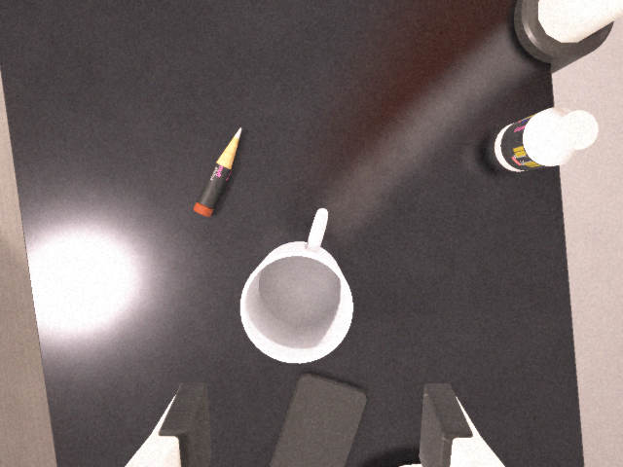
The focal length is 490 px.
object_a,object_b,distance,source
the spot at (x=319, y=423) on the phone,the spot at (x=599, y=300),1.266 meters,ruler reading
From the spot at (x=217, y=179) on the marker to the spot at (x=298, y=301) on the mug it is 0.144 meters.
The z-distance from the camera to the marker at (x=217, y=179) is 0.469 meters.
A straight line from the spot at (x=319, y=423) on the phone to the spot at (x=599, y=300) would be 1.266 meters long.
